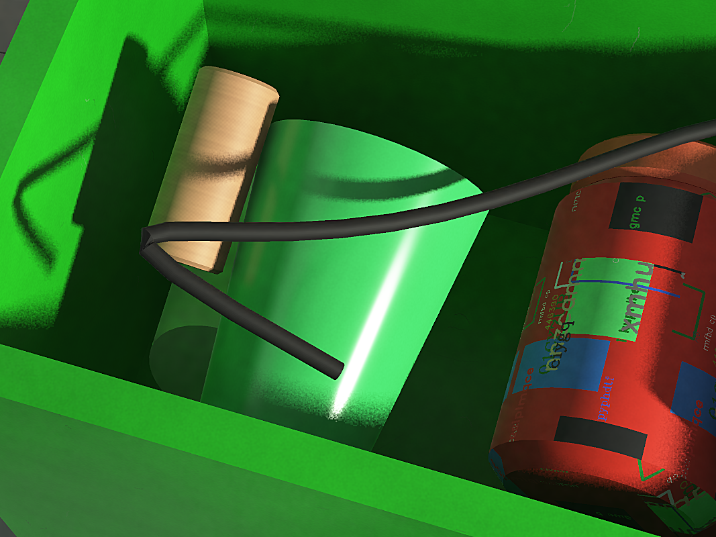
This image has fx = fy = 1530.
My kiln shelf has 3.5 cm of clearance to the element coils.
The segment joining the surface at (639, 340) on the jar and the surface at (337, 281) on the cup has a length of 8.6 cm.
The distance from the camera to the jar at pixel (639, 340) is 42.7 cm.
